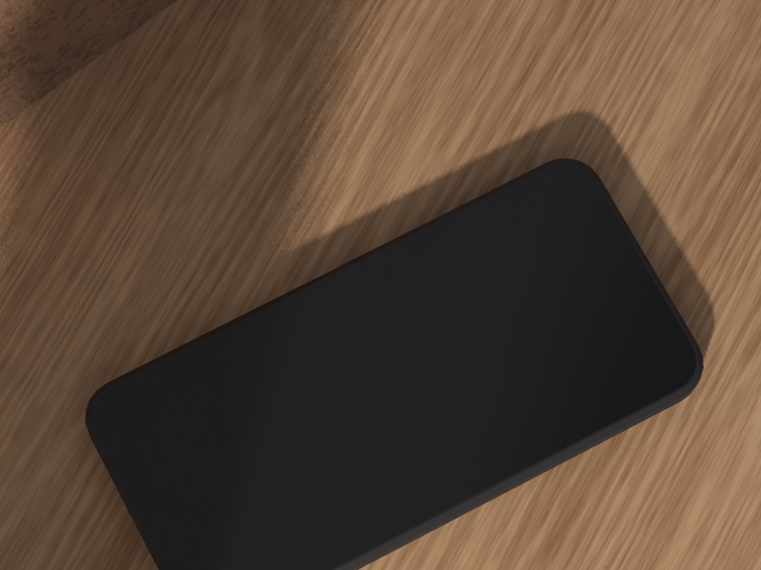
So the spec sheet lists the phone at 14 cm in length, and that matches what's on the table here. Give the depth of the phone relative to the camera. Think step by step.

Actual span = 14.0 cm (from the question)
Edge pixels: (136, 526), (648, 261)
Span in the image = sqrt((648 - 136)^2 + (526 - 261)^2) = 577 px
Focal length: about 2220 px
Distance from the camera = focal length * actual span / span in the image = 2220 * 14.0 / 577 = 53.9 cm
